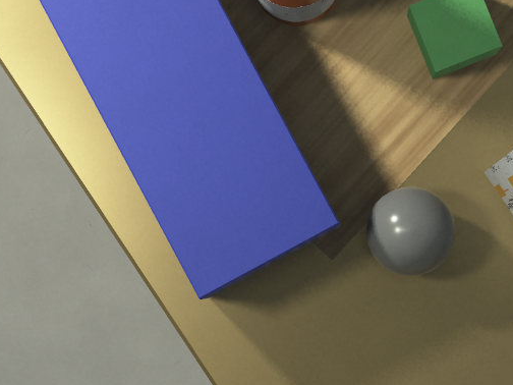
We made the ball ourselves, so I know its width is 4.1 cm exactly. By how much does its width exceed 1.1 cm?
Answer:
3 cm
